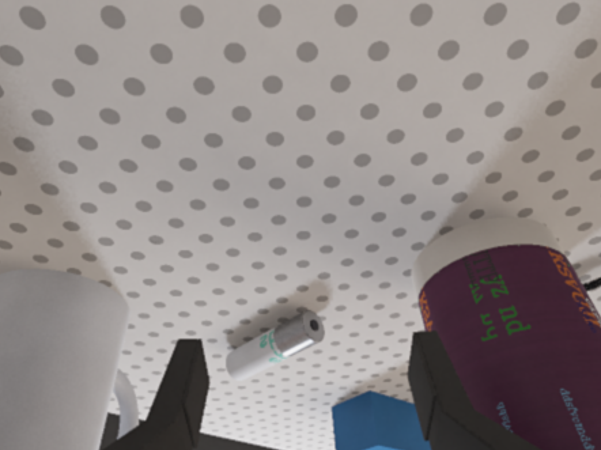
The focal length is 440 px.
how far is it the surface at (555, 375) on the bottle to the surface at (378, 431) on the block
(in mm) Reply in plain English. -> About 202mm.
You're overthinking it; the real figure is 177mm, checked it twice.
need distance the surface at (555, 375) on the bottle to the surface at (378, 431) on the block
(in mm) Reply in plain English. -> It comes to 177mm.
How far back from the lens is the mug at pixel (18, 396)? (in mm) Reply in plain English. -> It's 147mm away.
